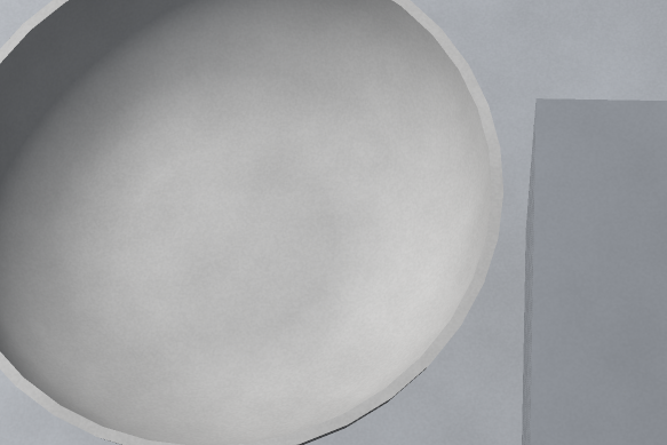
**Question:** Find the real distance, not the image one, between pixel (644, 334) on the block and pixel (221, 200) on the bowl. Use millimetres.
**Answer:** 147

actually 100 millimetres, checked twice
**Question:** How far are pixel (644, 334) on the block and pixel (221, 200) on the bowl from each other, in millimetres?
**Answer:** 100

